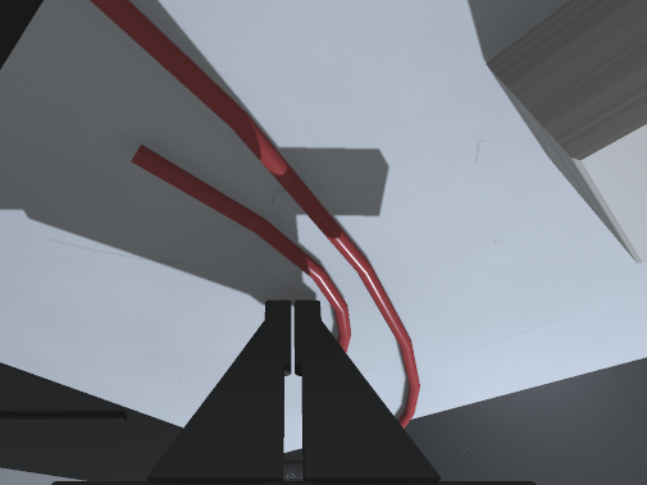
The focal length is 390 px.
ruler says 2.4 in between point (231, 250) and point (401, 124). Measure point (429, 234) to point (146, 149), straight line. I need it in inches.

About 3.1 in

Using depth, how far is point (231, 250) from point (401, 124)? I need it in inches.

2.4 in

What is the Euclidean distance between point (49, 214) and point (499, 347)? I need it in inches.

About 6.6 in

